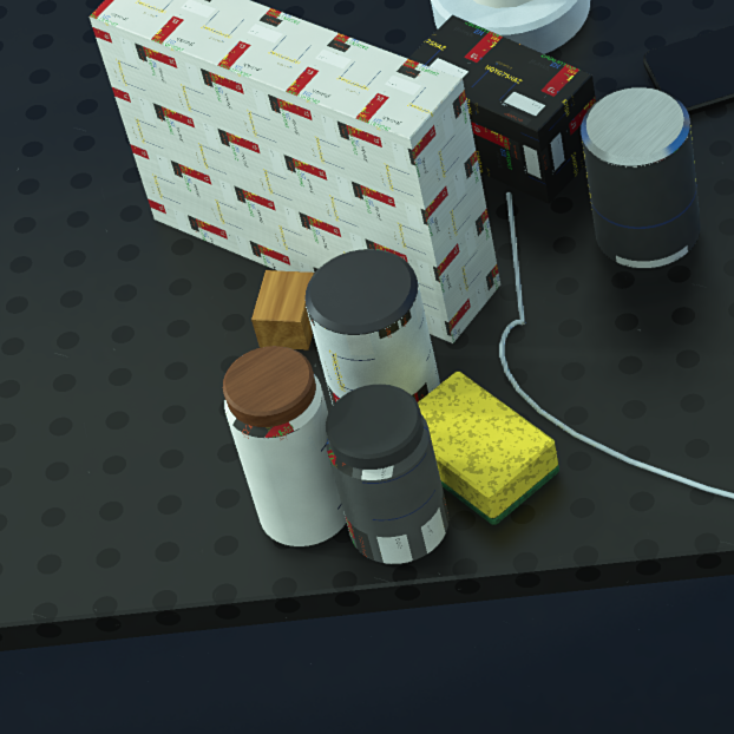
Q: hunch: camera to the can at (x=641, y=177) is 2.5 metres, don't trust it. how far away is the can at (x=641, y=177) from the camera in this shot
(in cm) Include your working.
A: Actual span ≈ 7.2 cm
Edges: (589, 185), (694, 170)
Span in the image = sqrt((694 - 589)^2 + (185 - 170)^2) = 106 px
Focal length ≈ 2770 px
Distance from the camera = focal length * actual span / span in the image = 2770 * 7.2 / 106 = 188.2 cm
